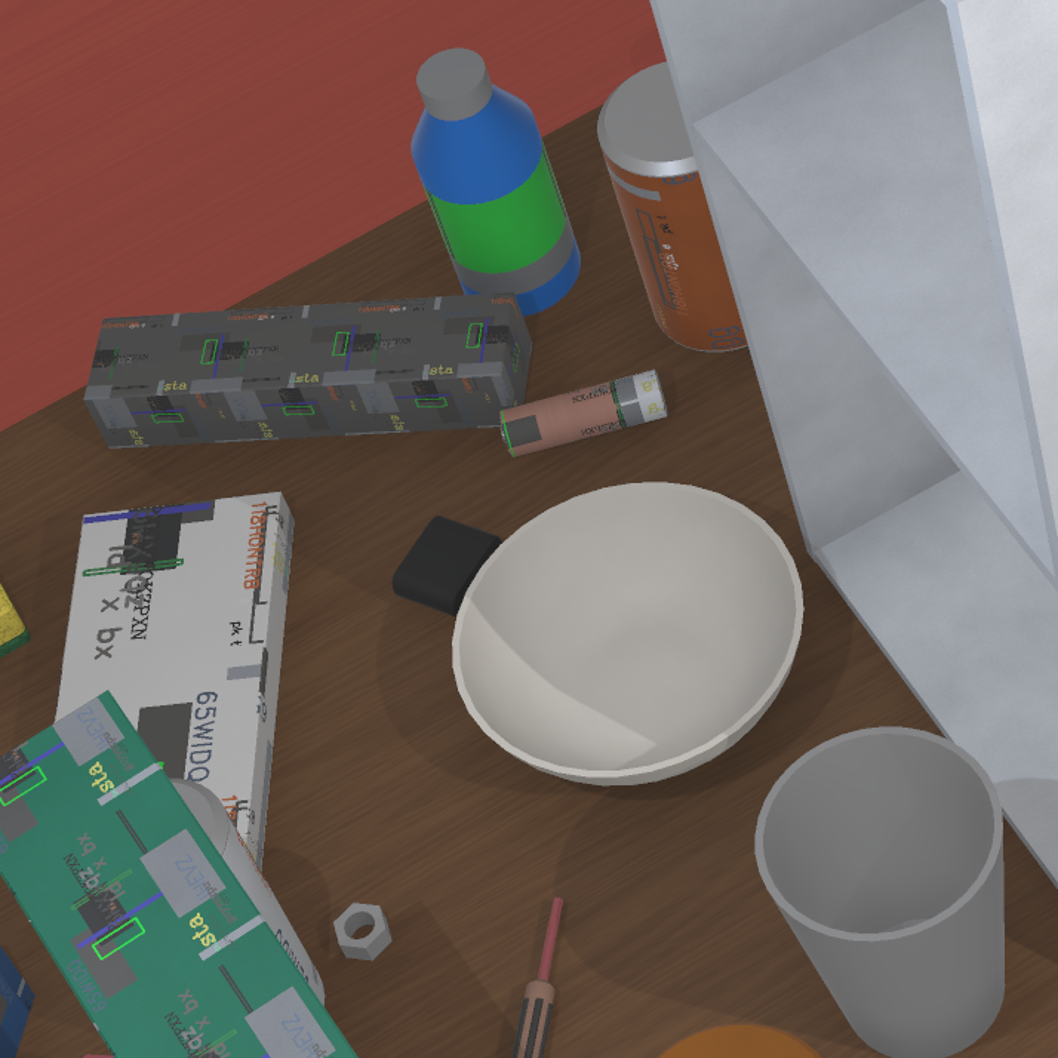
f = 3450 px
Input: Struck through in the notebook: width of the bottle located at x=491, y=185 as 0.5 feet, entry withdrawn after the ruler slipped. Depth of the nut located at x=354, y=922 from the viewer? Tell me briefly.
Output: Around 4.5 feet.
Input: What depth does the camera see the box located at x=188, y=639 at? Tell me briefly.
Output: 4.7 feet from the camera.
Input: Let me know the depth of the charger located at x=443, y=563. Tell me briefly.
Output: 4.7 feet from the camera.
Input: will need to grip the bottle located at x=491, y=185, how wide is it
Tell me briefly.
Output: The bottle located at x=491, y=185: about 0.2 feet.
